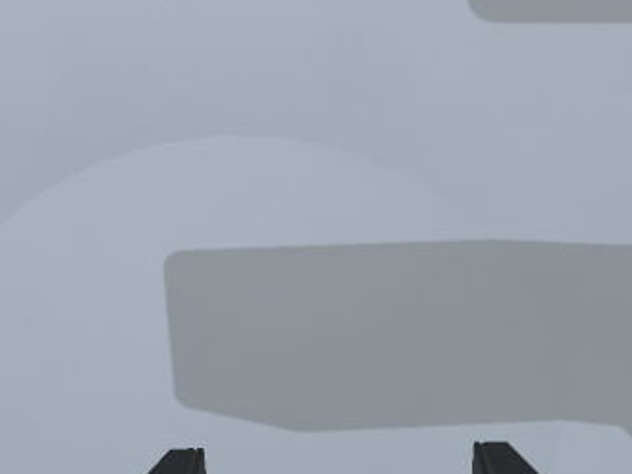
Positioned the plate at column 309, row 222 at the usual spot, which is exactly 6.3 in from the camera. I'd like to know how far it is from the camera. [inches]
6.3

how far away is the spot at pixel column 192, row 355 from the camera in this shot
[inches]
6.7

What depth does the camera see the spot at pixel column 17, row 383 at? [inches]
6.8

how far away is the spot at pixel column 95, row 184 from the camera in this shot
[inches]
6.1

